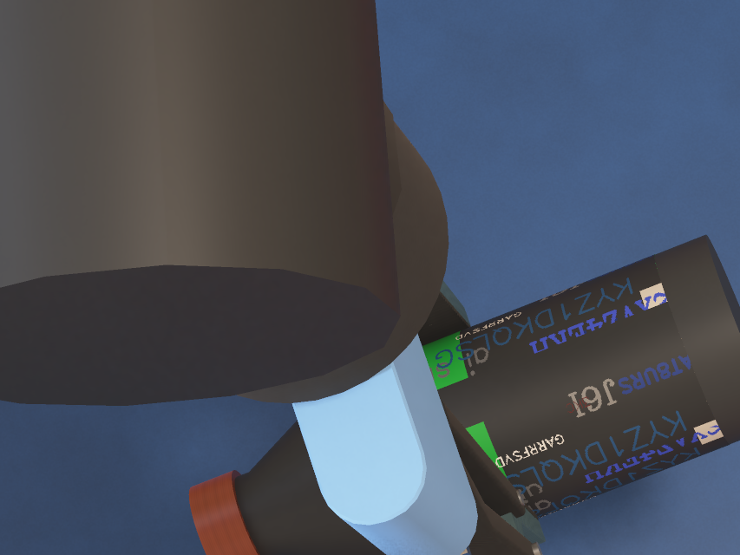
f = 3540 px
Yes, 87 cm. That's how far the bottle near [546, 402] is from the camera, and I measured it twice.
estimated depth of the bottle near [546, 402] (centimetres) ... 87
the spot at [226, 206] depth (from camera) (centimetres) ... 58.7
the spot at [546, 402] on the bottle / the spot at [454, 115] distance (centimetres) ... 25.4
